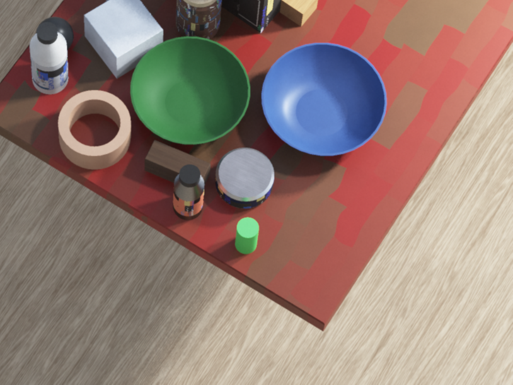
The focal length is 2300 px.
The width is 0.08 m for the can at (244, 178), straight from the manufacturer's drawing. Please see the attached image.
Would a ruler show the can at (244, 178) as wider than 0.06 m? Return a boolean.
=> true
